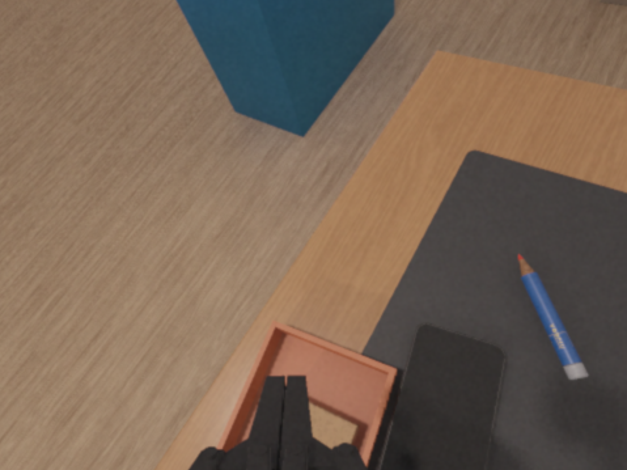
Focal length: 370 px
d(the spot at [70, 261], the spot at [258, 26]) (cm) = 129.8
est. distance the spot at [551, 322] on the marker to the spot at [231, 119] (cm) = 176.3
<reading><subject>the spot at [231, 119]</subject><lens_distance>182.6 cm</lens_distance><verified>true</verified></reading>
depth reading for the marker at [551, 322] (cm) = 29.9
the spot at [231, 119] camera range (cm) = 182.6
